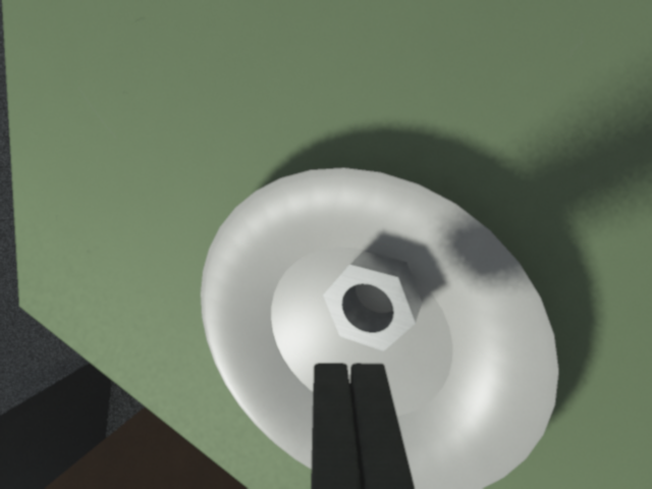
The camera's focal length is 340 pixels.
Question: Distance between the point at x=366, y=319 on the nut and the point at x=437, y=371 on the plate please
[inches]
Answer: 1.6 in

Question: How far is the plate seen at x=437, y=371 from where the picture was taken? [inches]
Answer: 5.8 in

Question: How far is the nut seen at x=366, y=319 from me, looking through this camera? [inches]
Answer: 5.6 in

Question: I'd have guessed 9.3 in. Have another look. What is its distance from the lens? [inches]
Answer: 5.6 in

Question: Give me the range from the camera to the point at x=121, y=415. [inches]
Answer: 84.6 in

